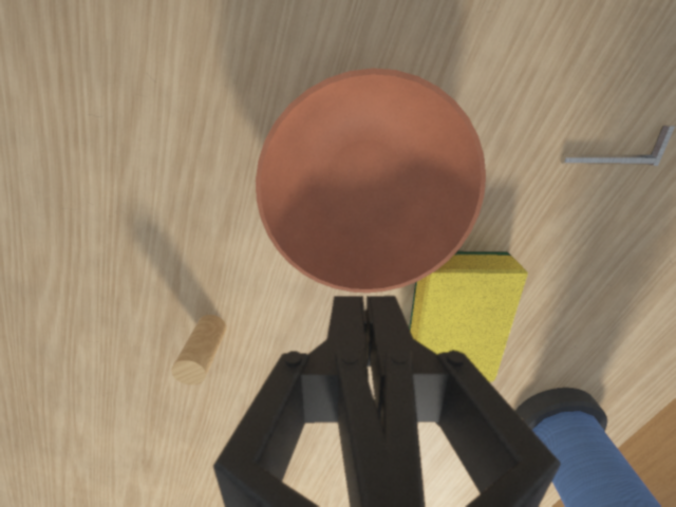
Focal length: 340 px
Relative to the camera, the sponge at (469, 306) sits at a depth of 26.4 centimetres.
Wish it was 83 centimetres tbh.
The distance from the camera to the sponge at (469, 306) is 26.4 centimetres.
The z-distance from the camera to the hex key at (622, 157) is 23.9 centimetres.
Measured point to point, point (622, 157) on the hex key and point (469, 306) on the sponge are 14.8 centimetres apart.
